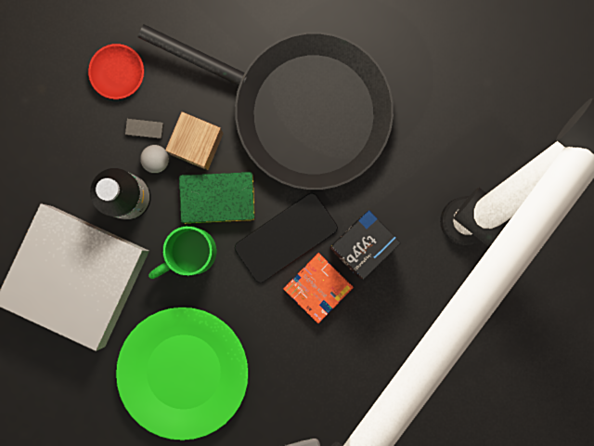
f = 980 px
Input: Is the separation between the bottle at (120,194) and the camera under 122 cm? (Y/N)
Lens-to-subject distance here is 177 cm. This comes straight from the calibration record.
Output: N
